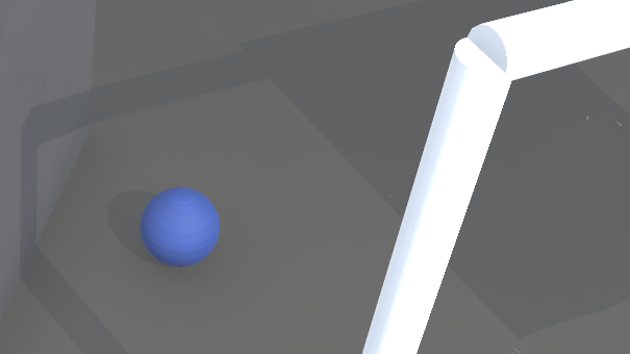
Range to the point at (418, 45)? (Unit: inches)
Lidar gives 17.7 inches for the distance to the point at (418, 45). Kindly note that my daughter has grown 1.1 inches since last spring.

17.7

